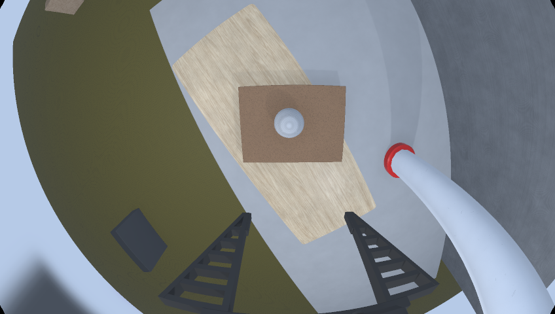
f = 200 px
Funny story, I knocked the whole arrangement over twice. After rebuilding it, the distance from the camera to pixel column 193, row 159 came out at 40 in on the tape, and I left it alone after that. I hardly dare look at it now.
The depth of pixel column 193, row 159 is 40 in.
